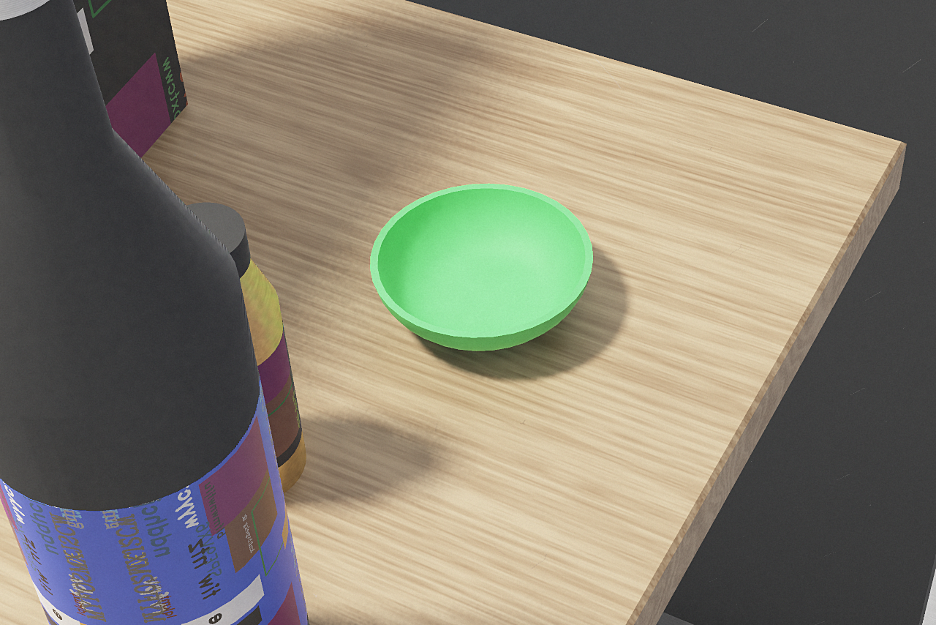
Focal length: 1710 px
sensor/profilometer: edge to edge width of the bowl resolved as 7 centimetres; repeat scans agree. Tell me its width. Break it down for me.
Actual size = 7.0 cm (from the question)
Answer: 7.0 cm
